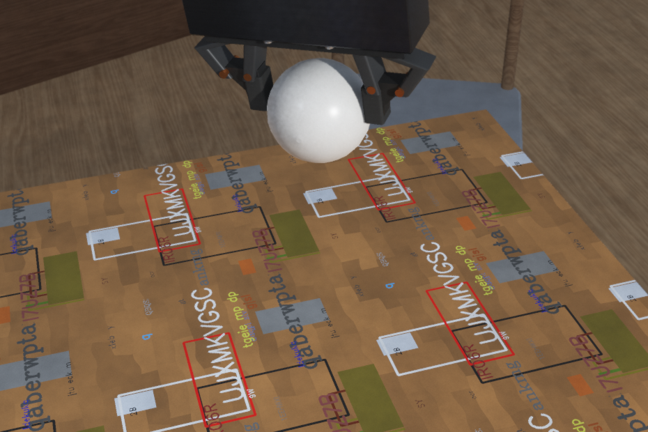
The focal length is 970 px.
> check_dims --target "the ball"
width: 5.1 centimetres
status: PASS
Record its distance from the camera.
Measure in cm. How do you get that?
True span ≈ 5.1 cm (given)
Endpoints: (267, 118), (361, 103)
Span in the image = √((361 - 267)² + (118 - 103)²) = 95 px
Distance from the camera = focal length × true span / span in the image = 970 × 5.1 / 95 = 52.1 cm
